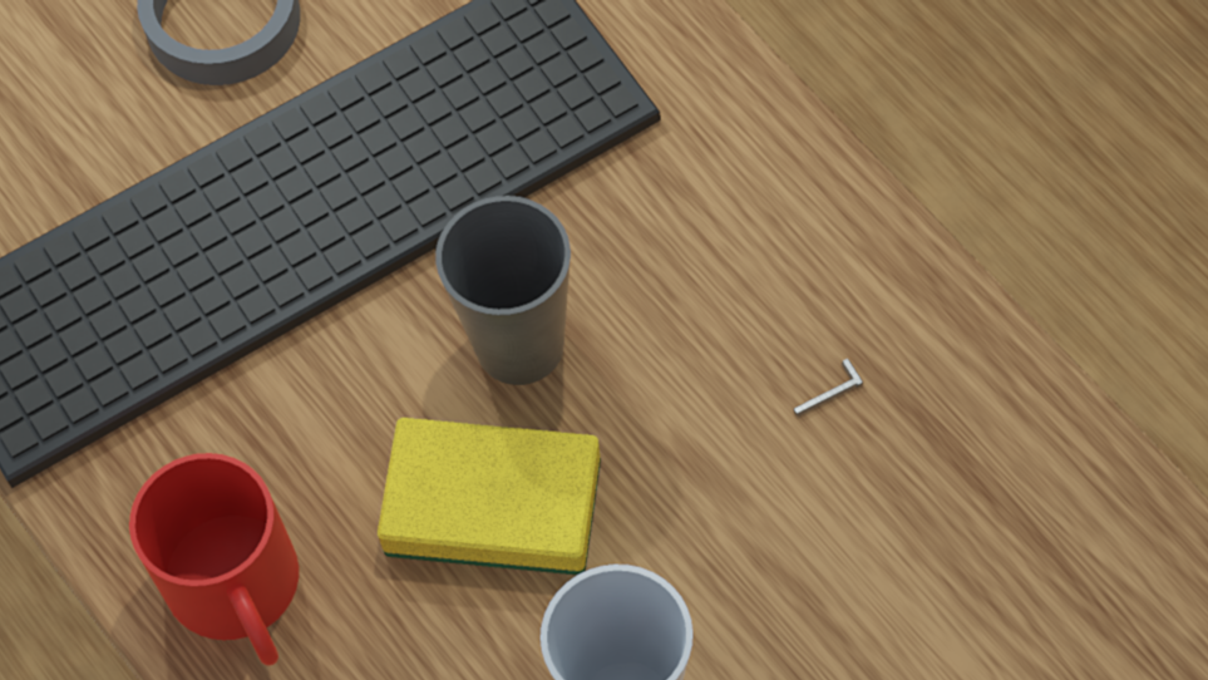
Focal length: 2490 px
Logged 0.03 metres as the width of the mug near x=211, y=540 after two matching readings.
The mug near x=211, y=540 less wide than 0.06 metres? yes
